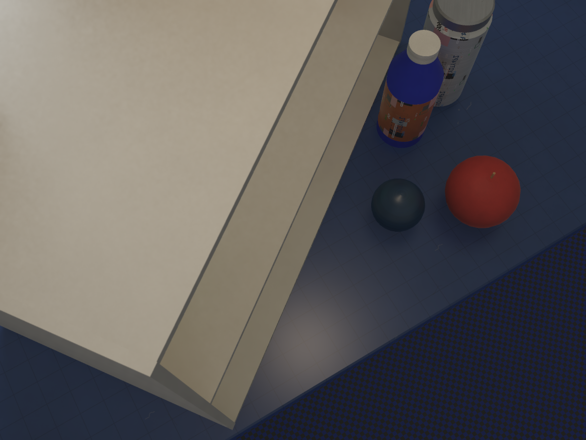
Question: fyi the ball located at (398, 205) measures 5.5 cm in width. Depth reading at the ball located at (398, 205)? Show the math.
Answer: Real span = 5.5 cm (as stated)
Edge pixels: (371, 205), (425, 205)
Span in pixels = 425 − 371 = 54 px
Focal length ≈ 640 px
Distance = focal length × real span / span in pixels = 640 × 5.5 / 54 = 65.2 cm
